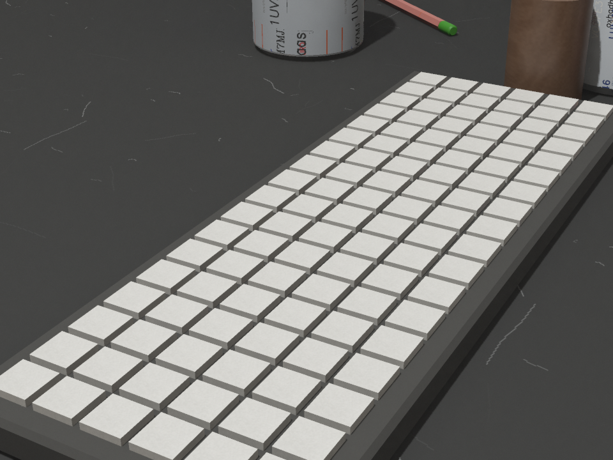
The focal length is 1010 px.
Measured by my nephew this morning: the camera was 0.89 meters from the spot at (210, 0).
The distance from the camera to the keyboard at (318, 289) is 0.425 meters.
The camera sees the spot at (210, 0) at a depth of 0.89 meters.
